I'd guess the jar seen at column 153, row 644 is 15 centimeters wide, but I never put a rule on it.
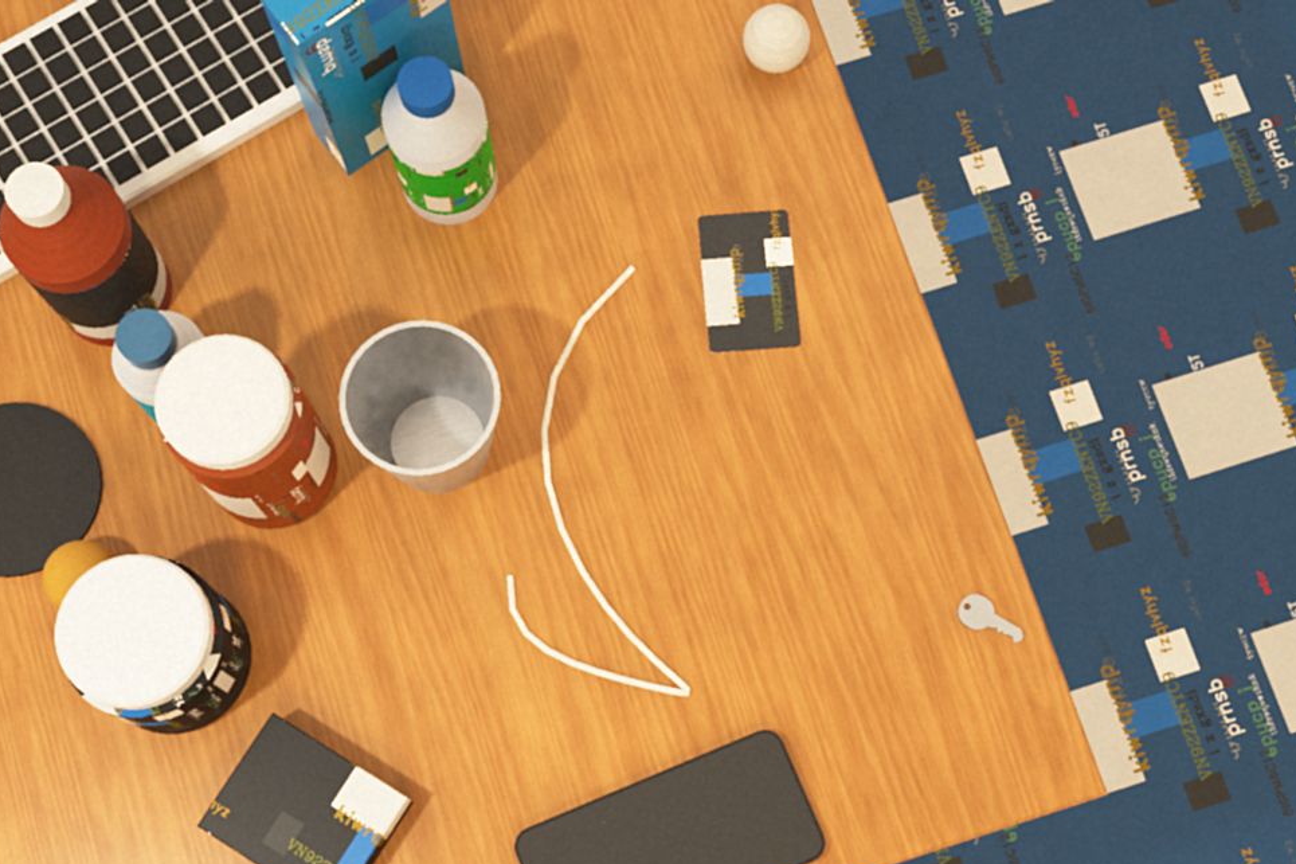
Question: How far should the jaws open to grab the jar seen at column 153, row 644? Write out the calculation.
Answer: Distance ≈ 99.5 cm
Edges: (64, 598), (243, 687)
Size in pixels = √((243 − 64)² + (687 − 598)²) = 200 px
Focal length ≈ 1870 px
Physical size = distance × size in pixels / focal length = 99.5 × 200 / 1870 = 10.6 cm
